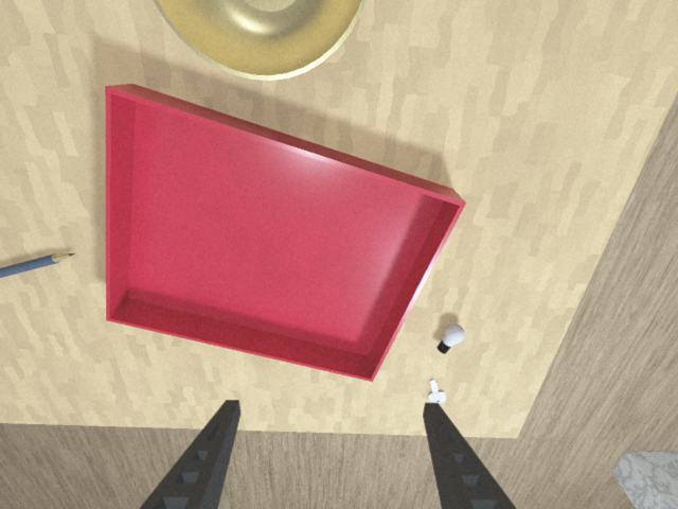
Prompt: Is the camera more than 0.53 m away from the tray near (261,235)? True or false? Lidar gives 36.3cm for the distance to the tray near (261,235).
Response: False

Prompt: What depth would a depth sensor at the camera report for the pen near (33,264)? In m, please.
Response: Approx. 0.372 m

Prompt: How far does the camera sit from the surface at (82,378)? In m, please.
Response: Approx. 0.469 m

